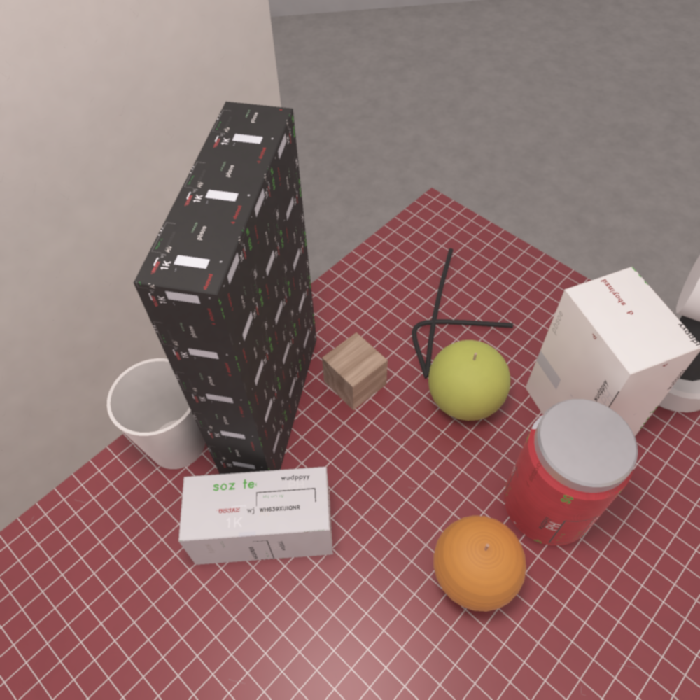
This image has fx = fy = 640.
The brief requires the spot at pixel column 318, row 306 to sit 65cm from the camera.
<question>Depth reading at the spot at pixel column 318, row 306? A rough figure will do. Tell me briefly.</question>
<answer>About 77cm from the camera.</answer>
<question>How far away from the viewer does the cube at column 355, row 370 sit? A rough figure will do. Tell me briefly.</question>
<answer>Roughly 66cm from the viewpoint.</answer>
